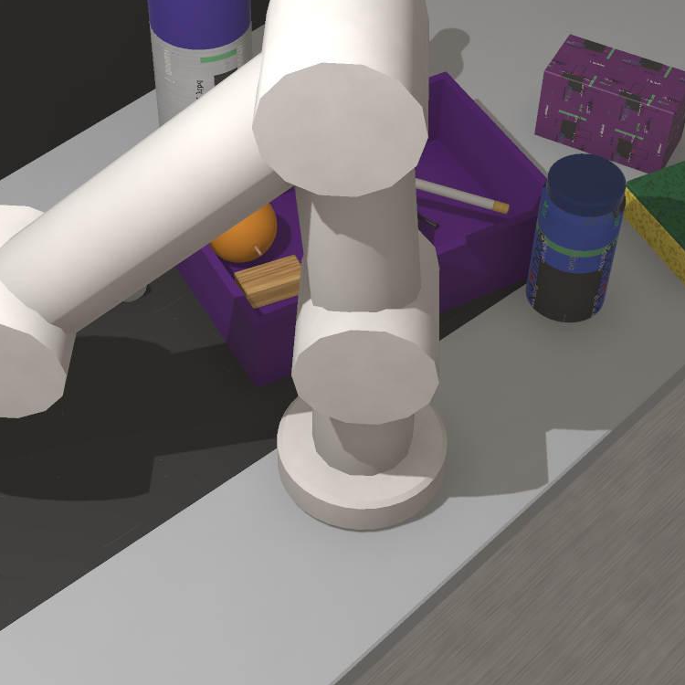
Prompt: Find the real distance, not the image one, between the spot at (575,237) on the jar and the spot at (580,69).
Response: roughly 254 mm

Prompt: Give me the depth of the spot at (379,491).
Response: roughly 1115 mm

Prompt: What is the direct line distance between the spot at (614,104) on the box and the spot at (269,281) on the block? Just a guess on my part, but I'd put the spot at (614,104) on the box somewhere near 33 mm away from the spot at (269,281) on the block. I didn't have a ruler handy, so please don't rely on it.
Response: roughly 367 mm

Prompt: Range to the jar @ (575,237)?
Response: roughly 1198 mm

